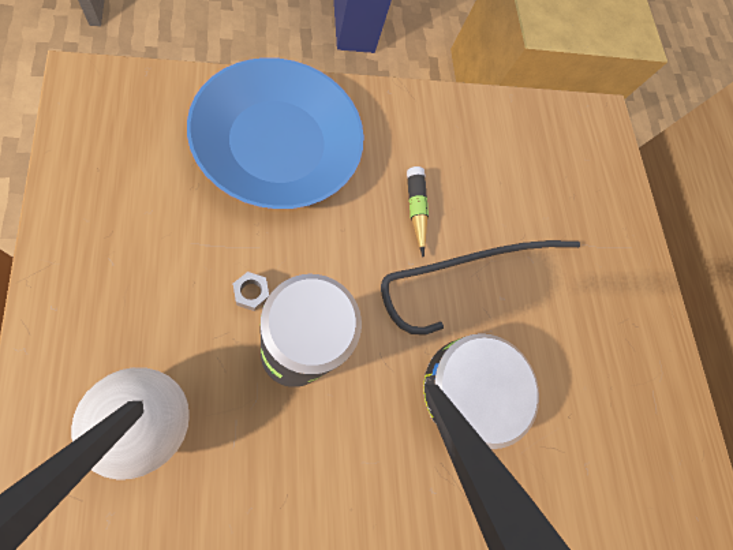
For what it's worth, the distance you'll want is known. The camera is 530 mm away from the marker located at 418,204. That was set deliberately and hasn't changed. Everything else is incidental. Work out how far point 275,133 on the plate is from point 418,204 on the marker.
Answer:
In the real scene, point 275,133 on the plate and point 418,204 on the marker are separated by 190 mm, point to point.
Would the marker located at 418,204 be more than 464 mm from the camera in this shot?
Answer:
Yes
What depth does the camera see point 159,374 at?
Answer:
The range from the camera to point 159,374 is 384 mm.
